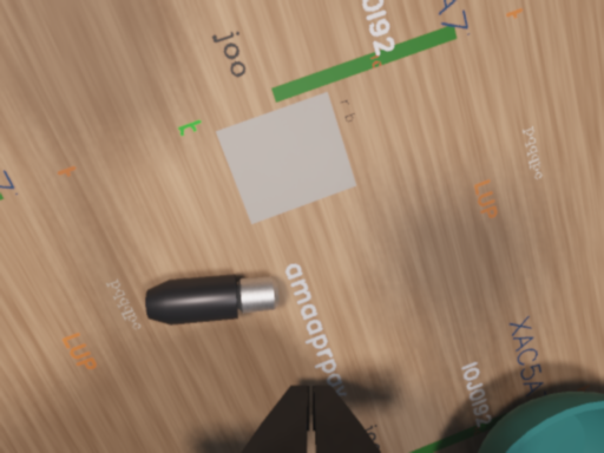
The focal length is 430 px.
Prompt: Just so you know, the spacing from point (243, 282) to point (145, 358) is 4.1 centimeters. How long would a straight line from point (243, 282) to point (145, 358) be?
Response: 4.1 centimeters

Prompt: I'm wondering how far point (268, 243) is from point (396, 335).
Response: approx. 5.4 centimeters

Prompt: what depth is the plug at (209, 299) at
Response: approx. 11.8 centimeters

